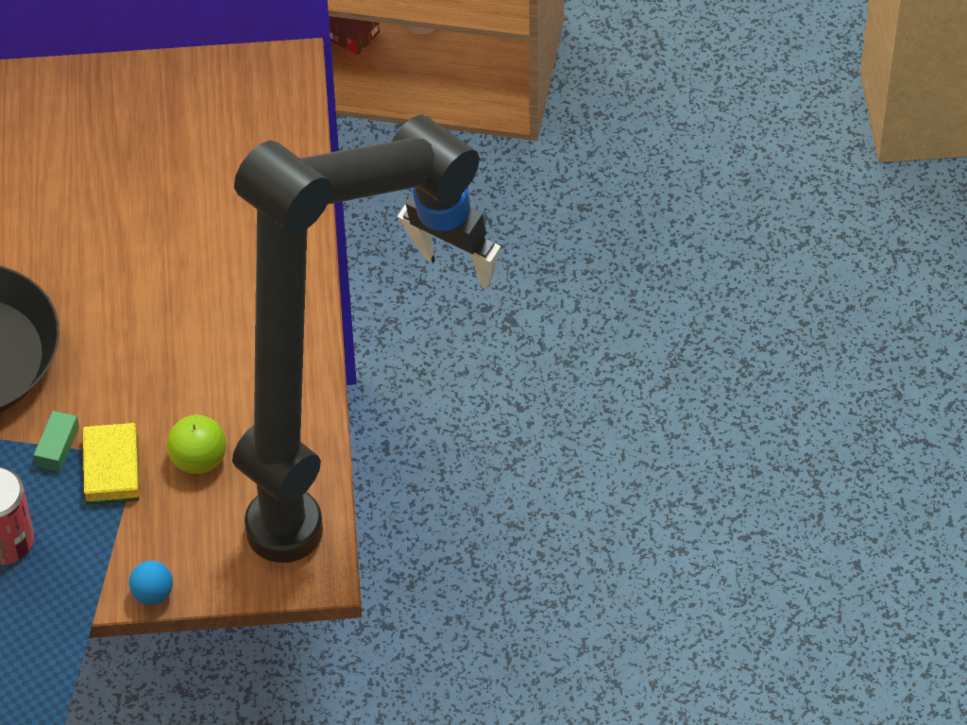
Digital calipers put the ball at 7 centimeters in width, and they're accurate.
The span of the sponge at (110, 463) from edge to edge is 9 centimeters.
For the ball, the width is 7 centimeters.
